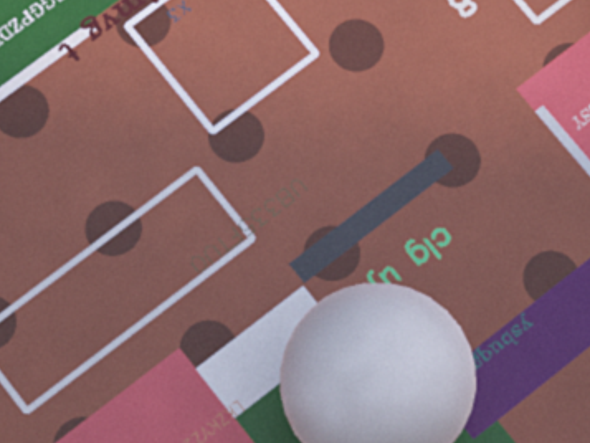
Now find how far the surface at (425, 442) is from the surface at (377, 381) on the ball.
2.4cm

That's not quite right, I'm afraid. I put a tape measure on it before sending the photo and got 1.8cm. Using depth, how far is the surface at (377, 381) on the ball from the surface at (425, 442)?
1.8cm

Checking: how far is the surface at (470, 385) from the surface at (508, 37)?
9.5cm

